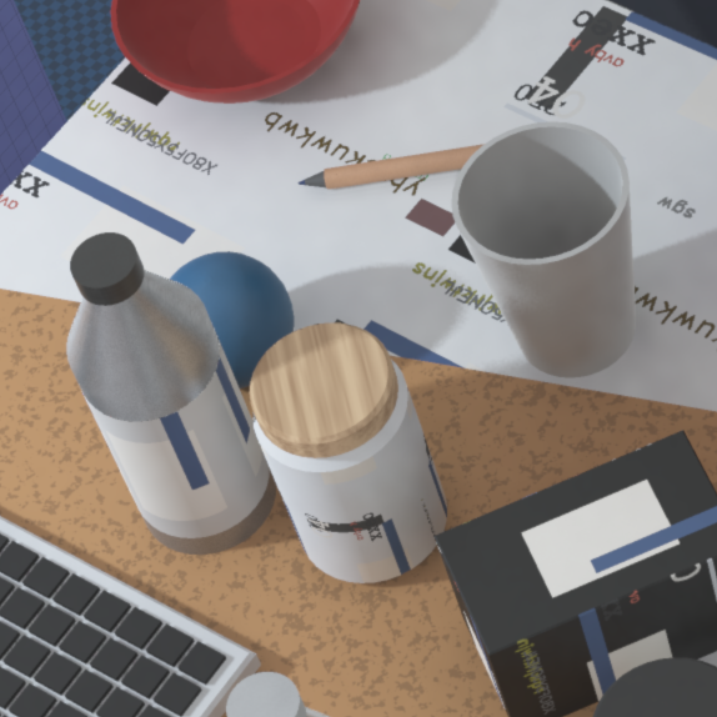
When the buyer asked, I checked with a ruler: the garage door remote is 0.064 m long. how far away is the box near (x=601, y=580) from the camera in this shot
1.5 m
